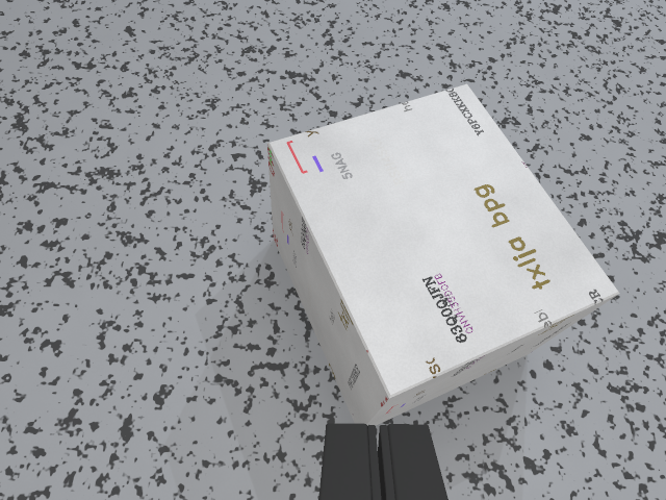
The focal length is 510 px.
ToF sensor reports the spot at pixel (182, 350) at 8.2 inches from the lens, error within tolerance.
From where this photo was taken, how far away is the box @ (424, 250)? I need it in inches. It's 6.2 inches away.
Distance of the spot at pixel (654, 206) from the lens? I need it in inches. That's 10.2 inches.
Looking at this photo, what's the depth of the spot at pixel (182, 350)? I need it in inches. You said it's 8.2 inches.
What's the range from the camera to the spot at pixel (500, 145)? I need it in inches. That's 7.1 inches.
